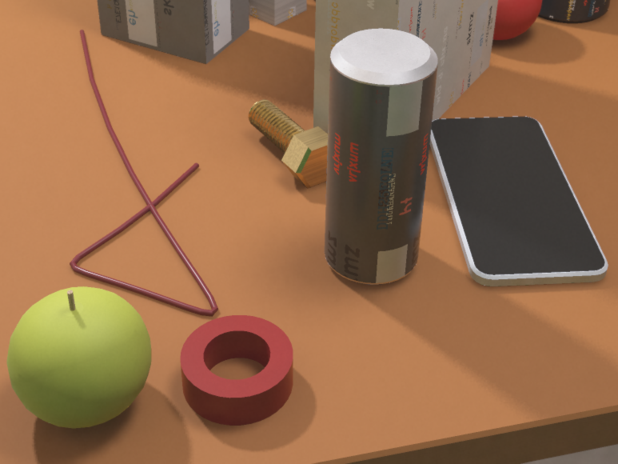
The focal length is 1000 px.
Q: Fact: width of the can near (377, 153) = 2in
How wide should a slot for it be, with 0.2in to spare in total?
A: 2.2in
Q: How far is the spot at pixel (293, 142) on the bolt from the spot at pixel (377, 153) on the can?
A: 4.9in
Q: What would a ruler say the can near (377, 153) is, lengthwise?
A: 5.3in
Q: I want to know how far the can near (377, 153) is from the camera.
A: 19in
